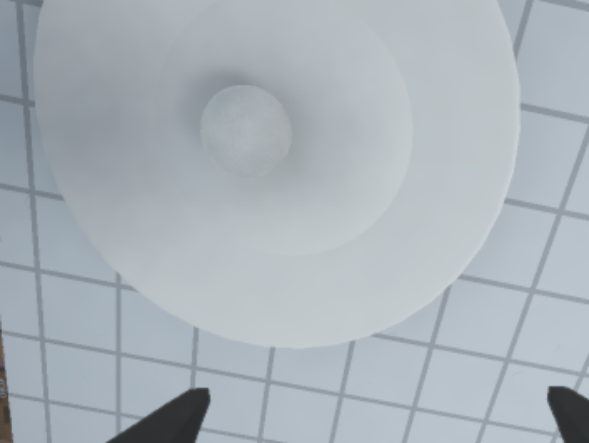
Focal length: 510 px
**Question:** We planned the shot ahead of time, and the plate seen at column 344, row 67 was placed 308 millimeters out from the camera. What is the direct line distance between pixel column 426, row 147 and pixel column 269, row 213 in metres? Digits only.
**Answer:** 0.107

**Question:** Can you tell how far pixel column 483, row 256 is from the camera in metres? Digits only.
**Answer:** 0.329

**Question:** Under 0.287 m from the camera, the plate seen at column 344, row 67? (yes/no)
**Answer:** No

